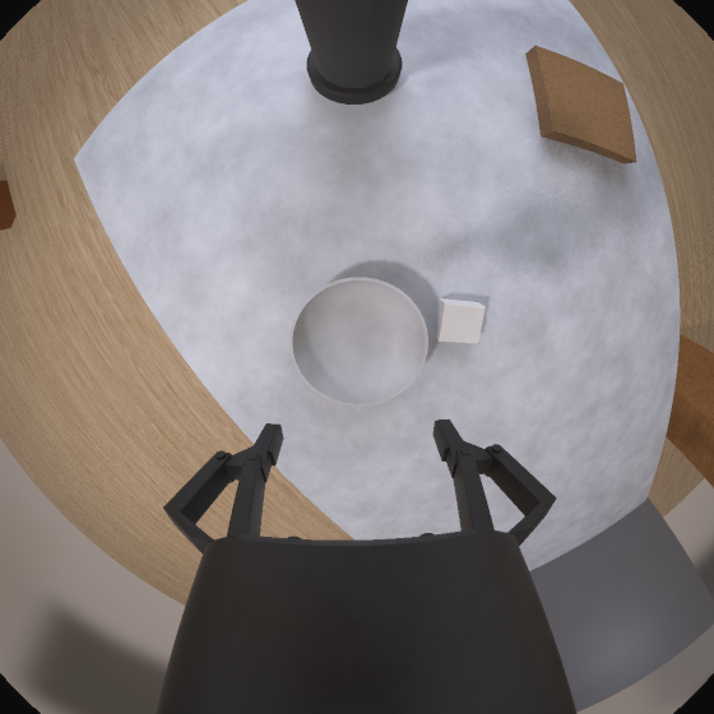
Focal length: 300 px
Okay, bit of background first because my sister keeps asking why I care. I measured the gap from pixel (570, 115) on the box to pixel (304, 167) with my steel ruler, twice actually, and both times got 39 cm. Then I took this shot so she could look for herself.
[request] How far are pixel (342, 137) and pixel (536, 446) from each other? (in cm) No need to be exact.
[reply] 64 cm
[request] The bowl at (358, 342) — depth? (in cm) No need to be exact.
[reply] 42 cm
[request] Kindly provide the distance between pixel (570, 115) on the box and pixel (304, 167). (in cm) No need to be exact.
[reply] 39 cm
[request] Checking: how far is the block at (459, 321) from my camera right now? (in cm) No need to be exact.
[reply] 38 cm
